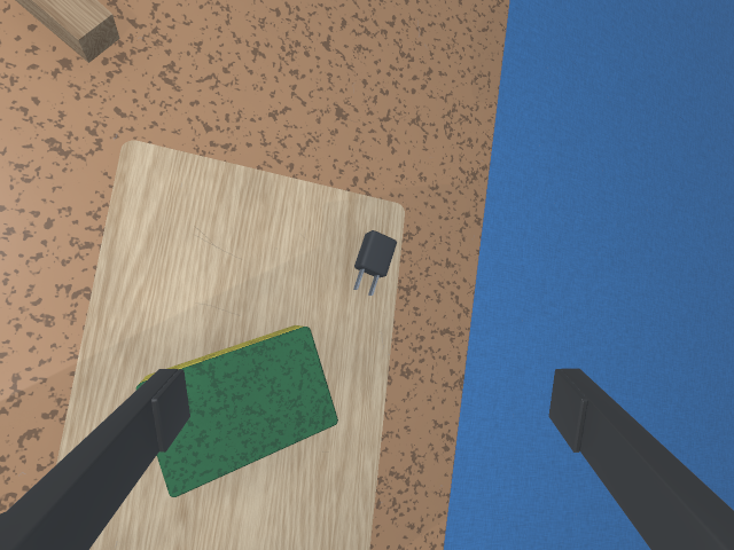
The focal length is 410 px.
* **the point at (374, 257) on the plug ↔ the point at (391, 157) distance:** 9.1 centimeters
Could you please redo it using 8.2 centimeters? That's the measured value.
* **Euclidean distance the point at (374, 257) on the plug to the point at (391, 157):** 8.2 centimeters
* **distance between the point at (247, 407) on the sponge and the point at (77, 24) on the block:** 22.2 centimeters
